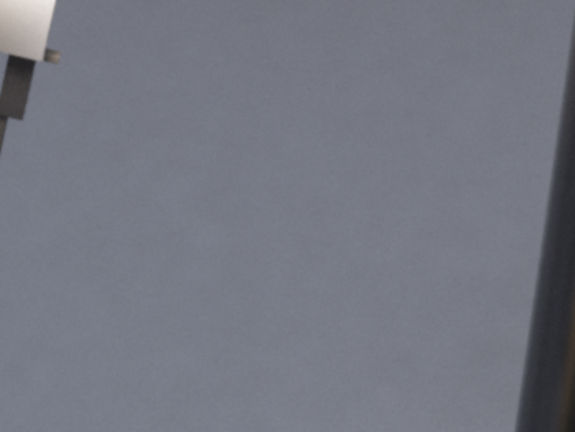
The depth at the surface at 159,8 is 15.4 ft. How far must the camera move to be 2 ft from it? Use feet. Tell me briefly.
That would be 13.4 ft.

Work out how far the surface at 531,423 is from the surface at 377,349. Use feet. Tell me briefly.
It comes to 5.9 ft.

